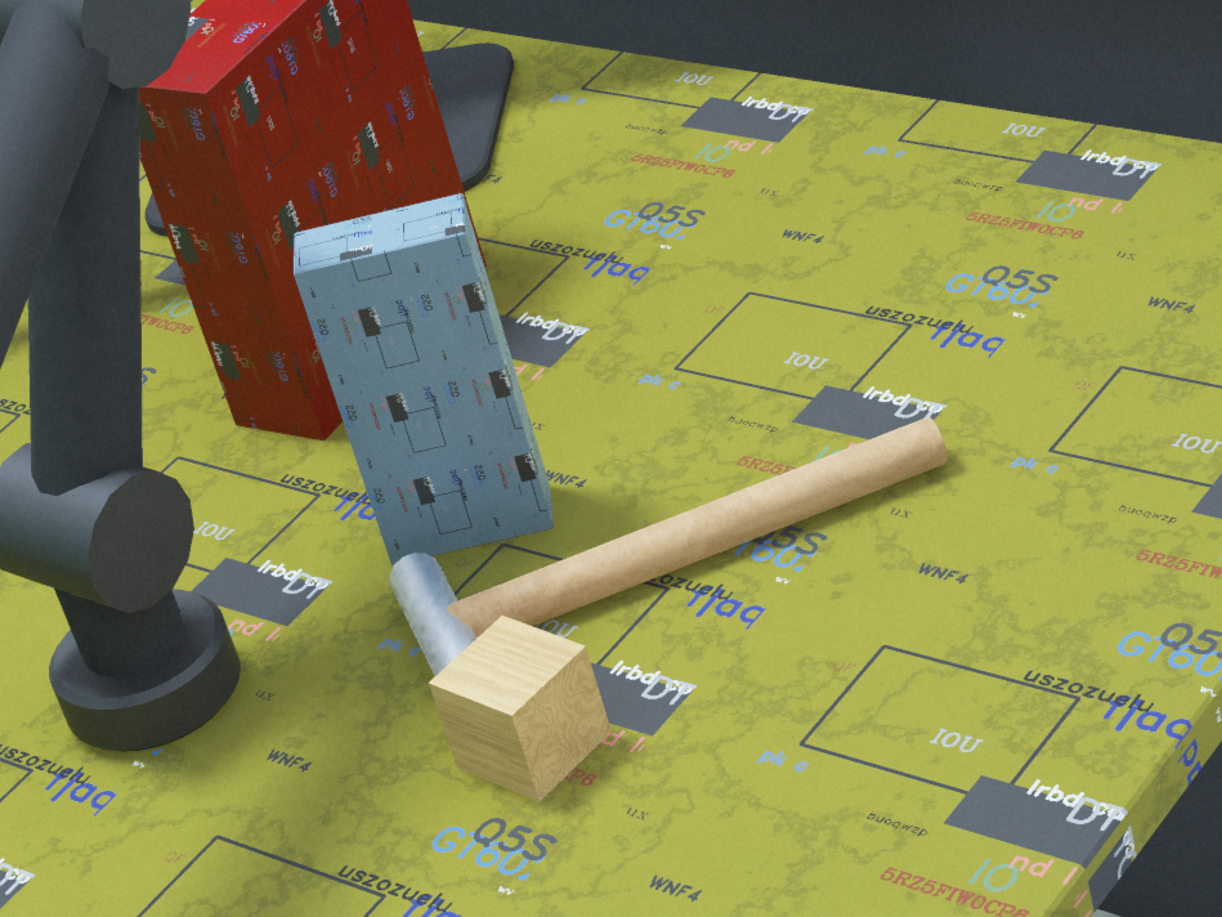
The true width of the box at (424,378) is 0.09m.
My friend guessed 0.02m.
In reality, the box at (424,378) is 0.09m wide.
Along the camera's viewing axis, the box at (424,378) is 1.73m out.
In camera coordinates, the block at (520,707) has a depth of 1.59m.
